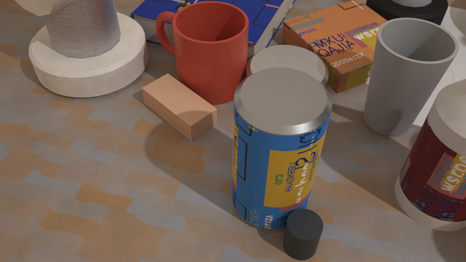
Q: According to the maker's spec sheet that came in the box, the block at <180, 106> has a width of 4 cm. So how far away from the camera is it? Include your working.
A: Real size = 4.0 cm (as stated)
Edges: (167, 121), (191, 90)
Apparent size = sqrt((191 - 167)^2 + (121 - 90)^2) = 39 px
Focal length ≈ 440 px
Depth = focal length * real size / apparent size = 440 * 4.0 / 39 = 45.1 cm
